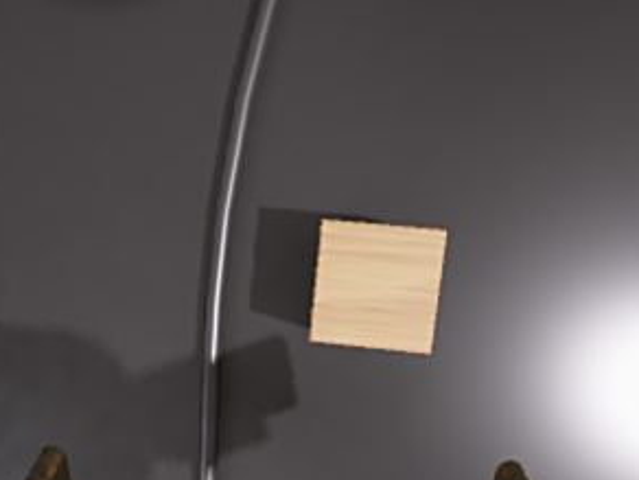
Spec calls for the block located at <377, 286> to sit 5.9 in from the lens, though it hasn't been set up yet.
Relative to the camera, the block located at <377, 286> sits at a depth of 6.4 in.
